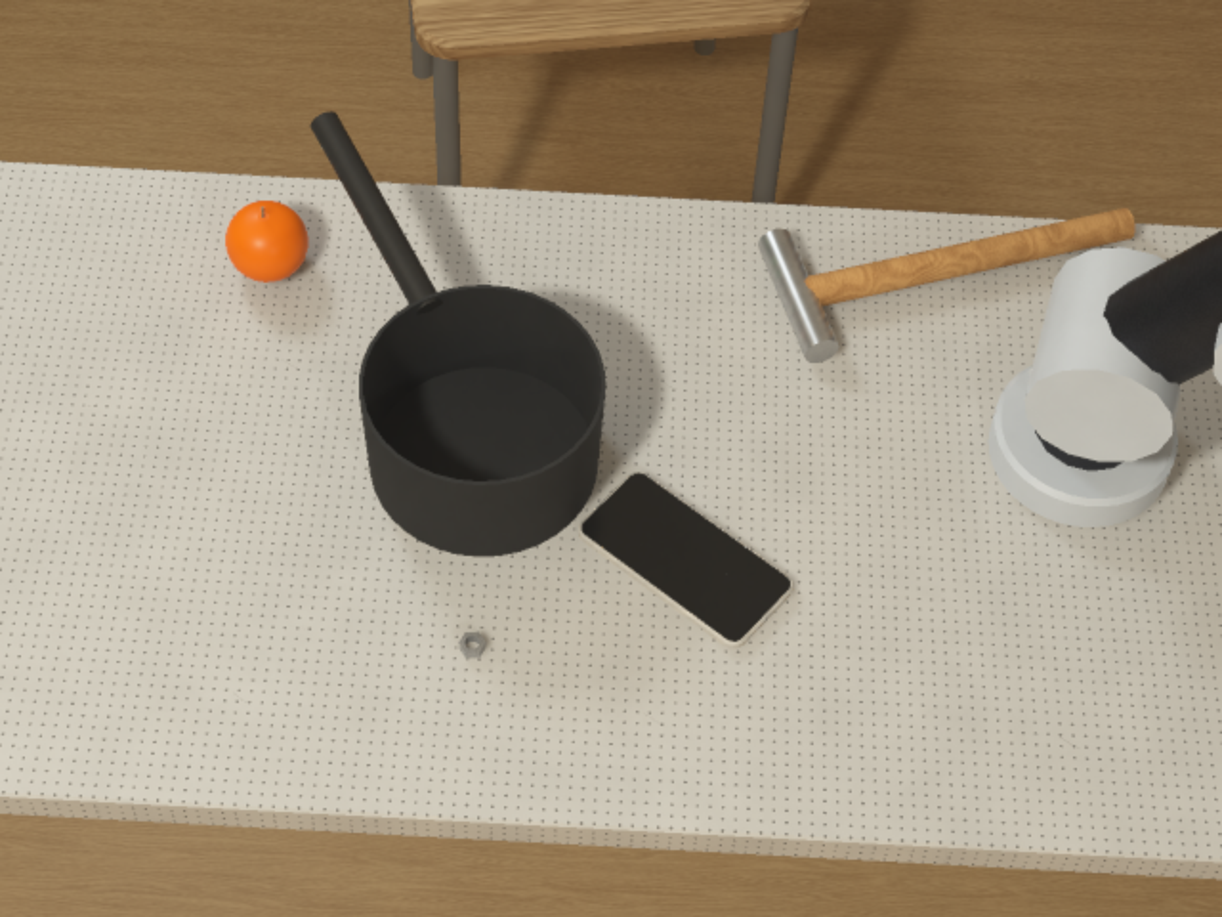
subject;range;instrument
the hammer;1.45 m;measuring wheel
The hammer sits 1.45 m from the camera.
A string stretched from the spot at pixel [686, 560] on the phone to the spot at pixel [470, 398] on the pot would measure 0.17 m.
